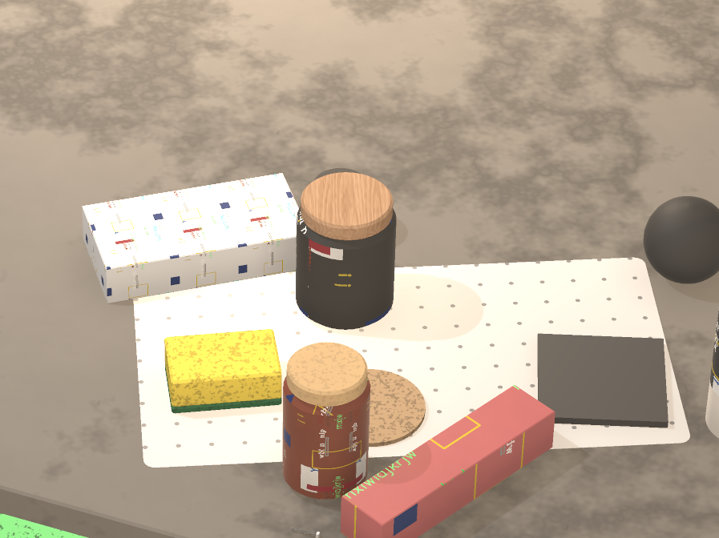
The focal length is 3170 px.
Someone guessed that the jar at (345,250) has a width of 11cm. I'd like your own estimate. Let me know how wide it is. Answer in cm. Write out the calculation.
Depth ≈ 253.2 cm
Edge pixels: (297, 249), (394, 252)
Size in the image = √((394 − 297)² + (252 − 249)²) = 97 px
True size = depth × size in the image / focal length = 253.2 × 97 / 3170 = 7.7 cm
